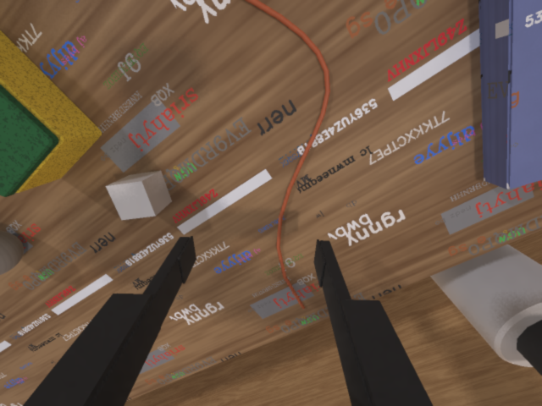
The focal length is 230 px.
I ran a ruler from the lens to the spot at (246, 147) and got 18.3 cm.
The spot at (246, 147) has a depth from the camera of 18.3 cm.
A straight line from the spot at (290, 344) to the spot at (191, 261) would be 64.9 cm long.
